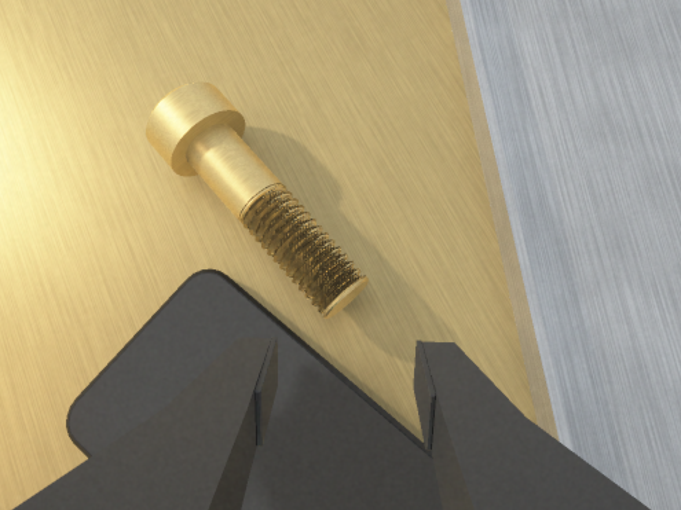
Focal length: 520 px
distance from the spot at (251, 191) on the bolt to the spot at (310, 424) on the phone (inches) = 3
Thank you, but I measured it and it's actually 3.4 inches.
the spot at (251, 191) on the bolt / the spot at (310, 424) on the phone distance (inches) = 3.4
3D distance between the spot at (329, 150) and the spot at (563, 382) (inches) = 5.2
